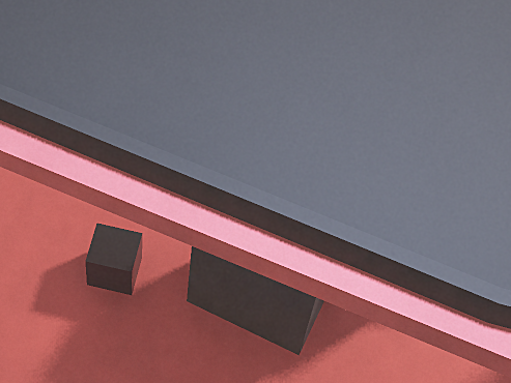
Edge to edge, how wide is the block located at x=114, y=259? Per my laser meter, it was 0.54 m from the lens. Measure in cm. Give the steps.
Distance from the camera = 54.0 cm, as given
Opposite edges: (88, 252), (139, 264)
Size in the image = sqrt((139 - 88)**2 + (264 - 252)**2) = 52 px
Focal length ~ 1210 px
True size = distance from the camera * size in the image / focal length = 54.0 * 52 / 1210 = 2.3 cm
